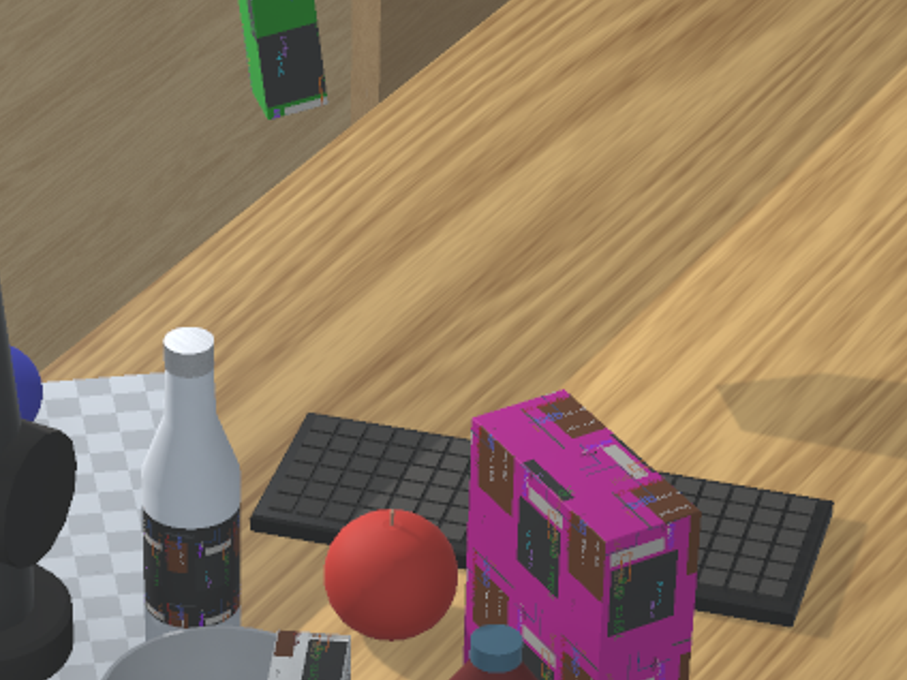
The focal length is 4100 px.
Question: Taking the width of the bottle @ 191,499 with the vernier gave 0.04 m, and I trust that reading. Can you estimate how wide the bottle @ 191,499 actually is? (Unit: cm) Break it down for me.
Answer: Real size = 4.0 cm (as stated)
No estimate is needed, so the answer is 4.0 cm.
